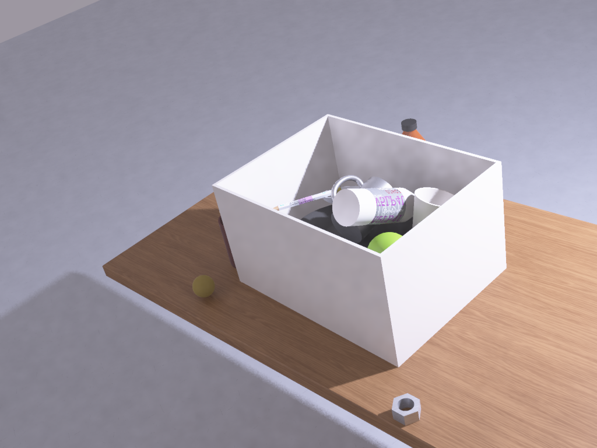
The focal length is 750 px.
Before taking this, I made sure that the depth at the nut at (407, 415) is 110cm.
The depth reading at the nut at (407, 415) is 110cm.
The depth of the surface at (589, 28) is 376.8cm.
